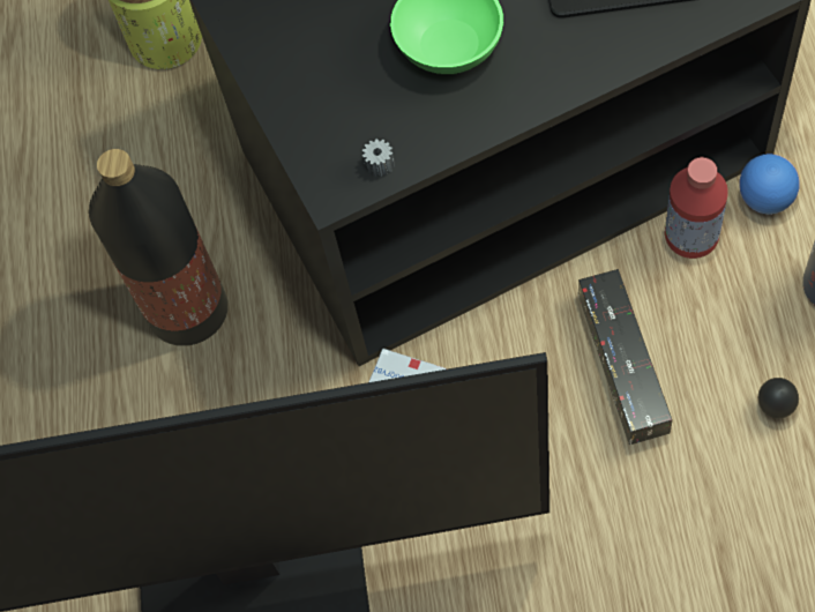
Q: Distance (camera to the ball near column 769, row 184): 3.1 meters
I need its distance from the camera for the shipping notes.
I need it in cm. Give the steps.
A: Depth = 310.0 cm, as given
No estimate is needed, so the answer is 310.0 cm.
